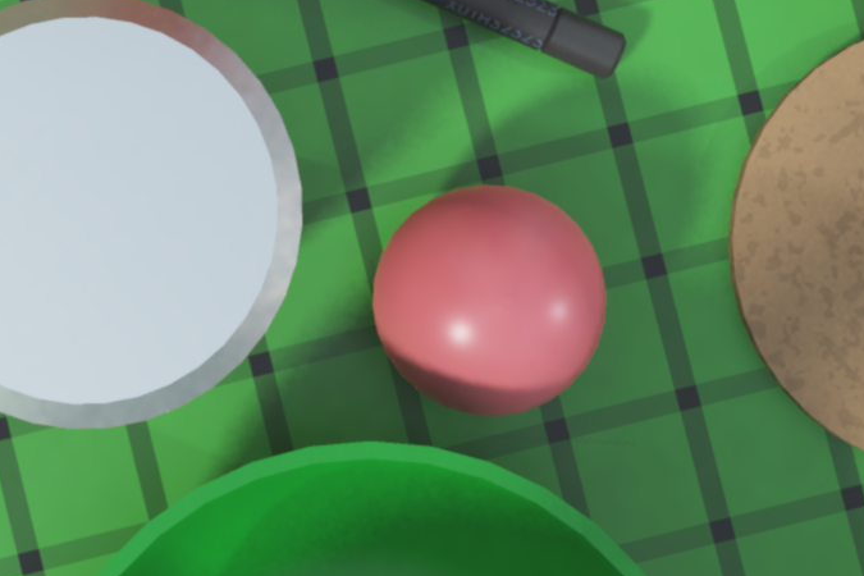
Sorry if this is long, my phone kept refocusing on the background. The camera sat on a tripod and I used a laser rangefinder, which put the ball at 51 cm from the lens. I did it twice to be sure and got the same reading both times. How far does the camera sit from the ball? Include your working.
Distance = 51.0 cm (given)
There's nothing to calculate: the depth is 51.0 cm.
